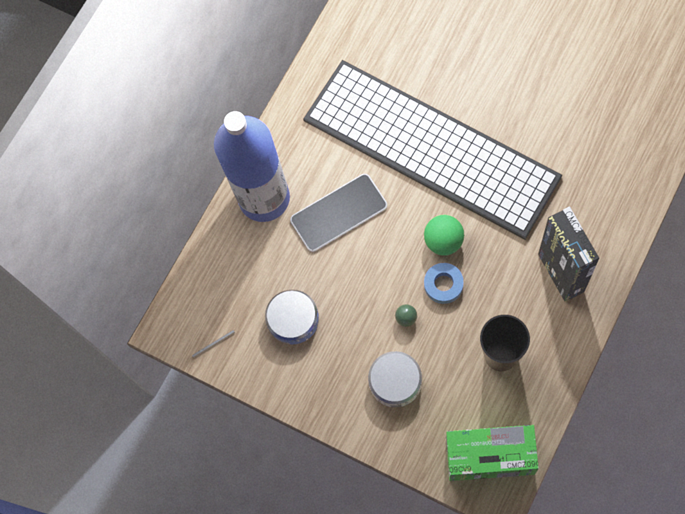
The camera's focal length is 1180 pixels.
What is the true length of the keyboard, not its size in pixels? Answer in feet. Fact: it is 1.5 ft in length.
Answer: 1.5 ft
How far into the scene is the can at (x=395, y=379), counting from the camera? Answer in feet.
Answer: 6.5 ft
